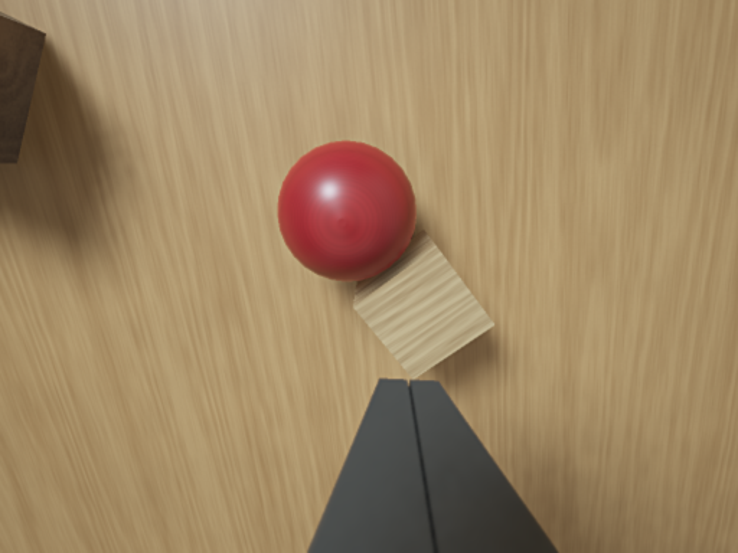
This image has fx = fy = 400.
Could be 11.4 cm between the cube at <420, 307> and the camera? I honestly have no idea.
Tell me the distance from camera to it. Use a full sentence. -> The cube at <420, 307> has a depth from the camera of 13.6 cm.
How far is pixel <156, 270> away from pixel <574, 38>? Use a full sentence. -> The vector from pixel <156, 270> to pixel <574, 38> has a length of 18.4 cm.
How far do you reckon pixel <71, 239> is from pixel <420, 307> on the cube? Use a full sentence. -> Between pixel <420, 307> on the cube and pixel <71, 239>, the distance is 14.5 cm.
